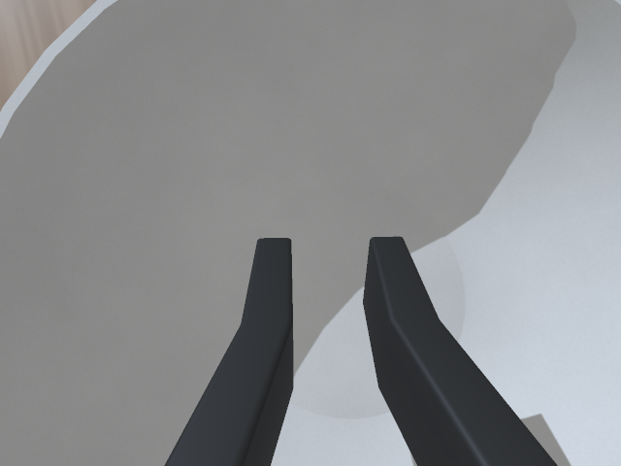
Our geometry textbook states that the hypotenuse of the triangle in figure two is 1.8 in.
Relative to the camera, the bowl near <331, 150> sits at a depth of 6.8 in.
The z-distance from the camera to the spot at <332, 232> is 6.7 in.
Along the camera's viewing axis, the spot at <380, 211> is 6.8 in out.
